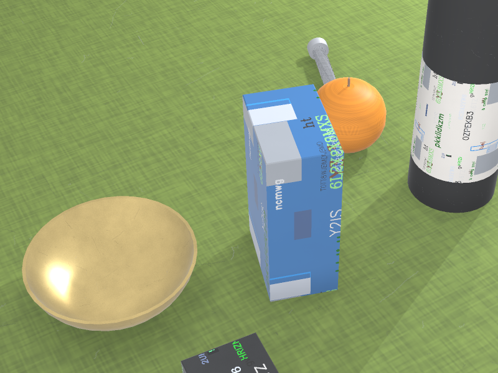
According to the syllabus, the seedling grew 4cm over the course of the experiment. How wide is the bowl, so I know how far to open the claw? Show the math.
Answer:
Depth ≈ 74.4 cm
Opposite edges: (27, 291), (194, 236)
Size in pixels = sqrt((194 - 27)^2 + (291 - 236)^2) = 176 px
Focal length ≈ 850 px
True size = depth * size in pixels / focal length = 74.4 * 176 / 850 = 15.4 cm
